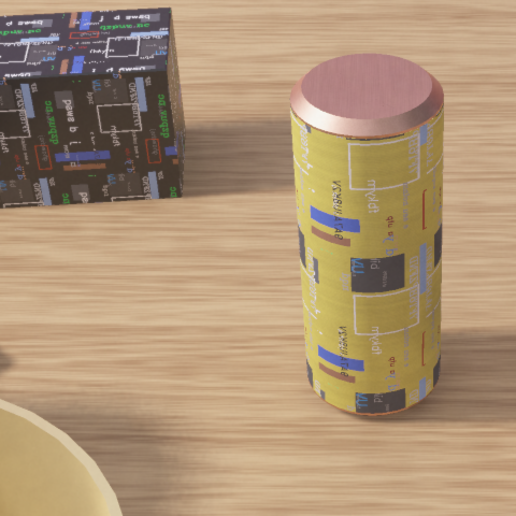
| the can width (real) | 2 inches |
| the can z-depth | 18.9 inches |
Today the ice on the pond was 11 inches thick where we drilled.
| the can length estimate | 5.4 inches |
